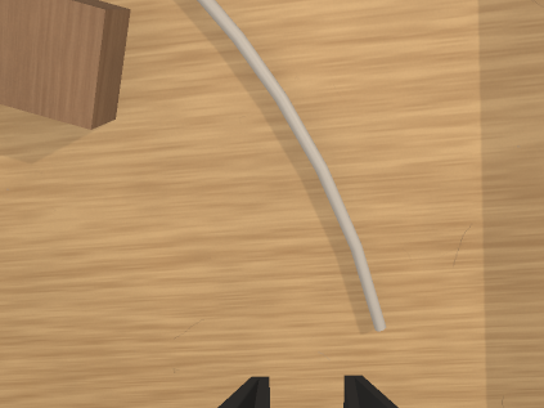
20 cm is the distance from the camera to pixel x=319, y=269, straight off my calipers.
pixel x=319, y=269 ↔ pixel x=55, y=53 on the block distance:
10.4 cm
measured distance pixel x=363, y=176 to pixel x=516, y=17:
6.4 cm
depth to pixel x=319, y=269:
20 cm
